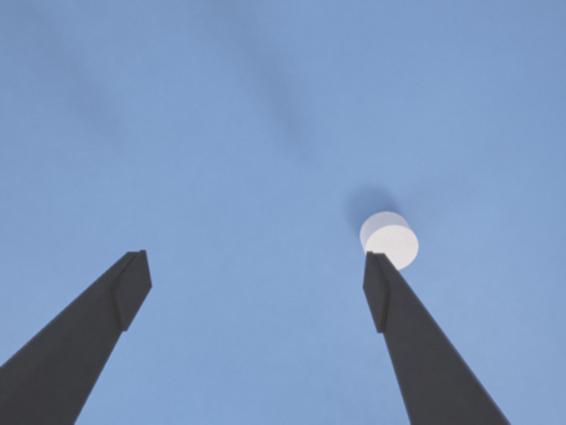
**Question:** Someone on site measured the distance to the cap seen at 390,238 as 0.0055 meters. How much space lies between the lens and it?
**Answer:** 0.0055 meters can't be right. It looks like about 0.148 meters.

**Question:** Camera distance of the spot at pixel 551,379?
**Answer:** Approx. 0.194 meters.

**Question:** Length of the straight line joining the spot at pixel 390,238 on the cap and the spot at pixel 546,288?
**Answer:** Approx. 0.088 meters.

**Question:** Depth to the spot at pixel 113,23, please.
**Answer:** Approx. 0.133 meters.

